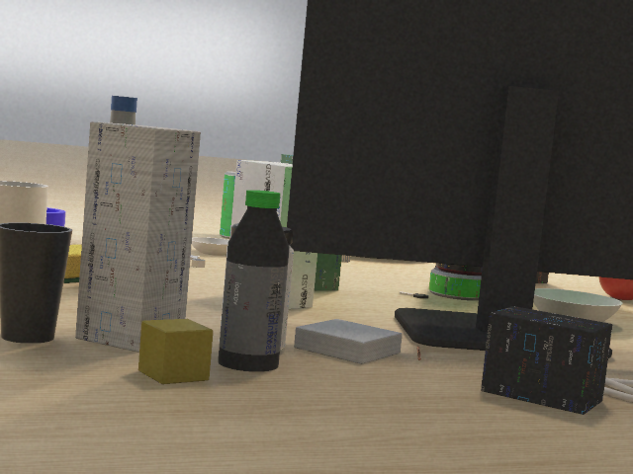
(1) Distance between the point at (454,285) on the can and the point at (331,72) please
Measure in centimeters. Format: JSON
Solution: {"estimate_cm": 41.2}
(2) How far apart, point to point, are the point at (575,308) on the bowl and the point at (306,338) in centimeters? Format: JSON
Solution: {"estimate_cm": 41.4}
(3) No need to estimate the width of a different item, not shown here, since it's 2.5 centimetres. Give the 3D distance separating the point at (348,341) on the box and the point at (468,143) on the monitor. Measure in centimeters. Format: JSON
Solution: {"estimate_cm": 29.2}
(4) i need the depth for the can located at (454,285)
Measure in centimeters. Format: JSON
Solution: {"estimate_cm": 133.9}
